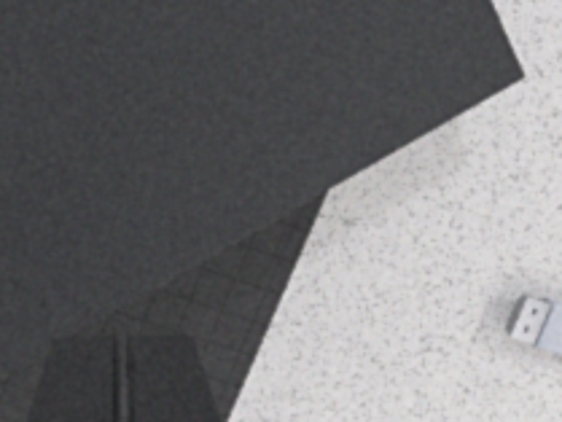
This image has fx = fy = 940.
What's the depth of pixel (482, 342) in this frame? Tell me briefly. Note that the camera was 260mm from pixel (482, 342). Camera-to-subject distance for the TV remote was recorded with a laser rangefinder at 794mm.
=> 260mm from the camera.
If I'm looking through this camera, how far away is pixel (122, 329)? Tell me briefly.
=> Depth: 231mm.
